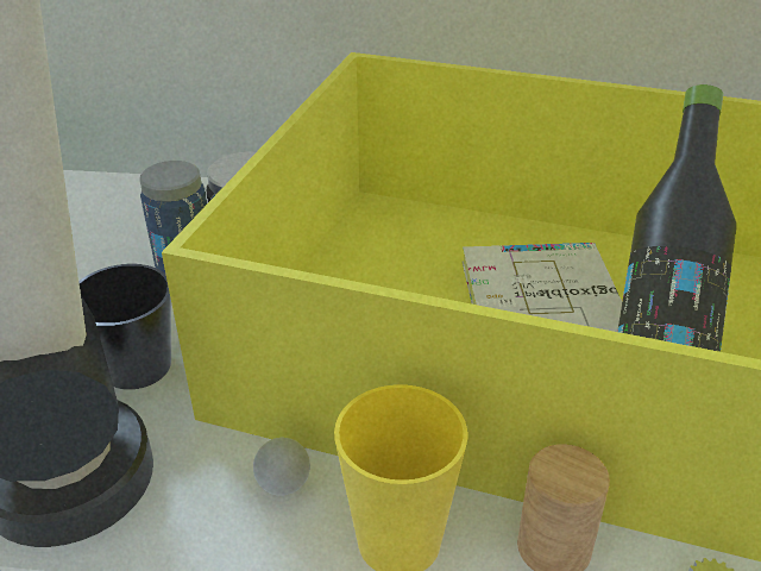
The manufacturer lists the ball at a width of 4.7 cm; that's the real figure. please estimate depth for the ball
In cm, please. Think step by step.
Actual span: about 4.7 cm (given)
Endpoints: (253, 466), (309, 466)
Apparent span = 309 - 253 = 56 px
Focal length: about 820 px
Depth = focal length * actual span / apparent span = 820 * 4.7 / 56 = 68.8 cm
